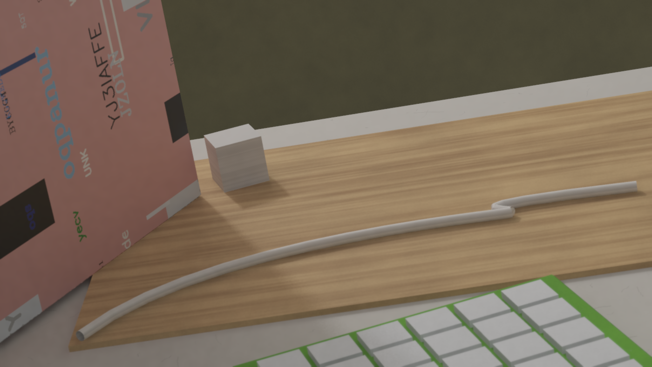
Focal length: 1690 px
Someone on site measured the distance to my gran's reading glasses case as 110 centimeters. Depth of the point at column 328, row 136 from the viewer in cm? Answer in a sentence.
Along the camera's viewing axis, the point at column 328, row 136 is 87.2 centimeters out.
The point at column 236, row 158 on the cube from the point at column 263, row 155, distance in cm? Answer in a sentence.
The distance from the point at column 236, row 158 on the cube to the point at column 263, row 155 is 1.3 centimeters.
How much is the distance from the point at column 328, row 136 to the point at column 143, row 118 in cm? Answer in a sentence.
A straight line from the point at column 328, row 136 to the point at column 143, row 118 would be 13.2 centimeters long.
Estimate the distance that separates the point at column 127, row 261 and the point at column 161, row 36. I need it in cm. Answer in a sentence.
Taking depth into account, the point at column 127, row 261 and the point at column 161, row 36 are 10.7 centimeters apart.
